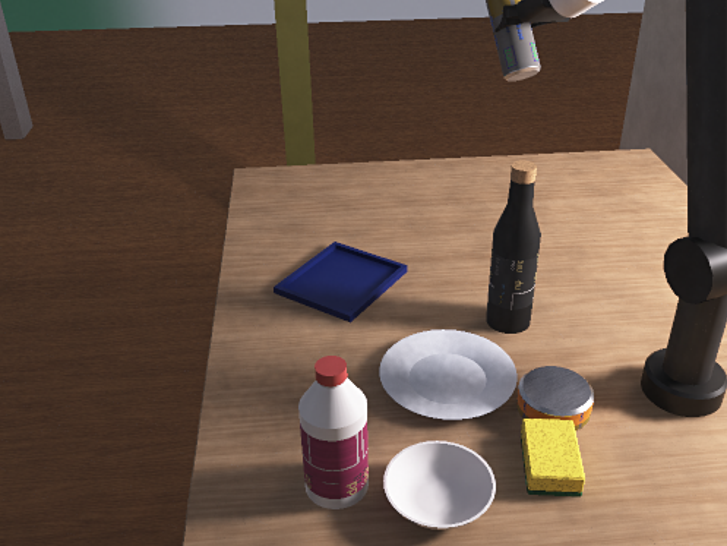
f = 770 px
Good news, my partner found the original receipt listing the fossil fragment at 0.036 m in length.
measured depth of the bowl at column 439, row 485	0.798 m
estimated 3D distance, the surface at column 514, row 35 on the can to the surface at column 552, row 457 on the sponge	0.58 m
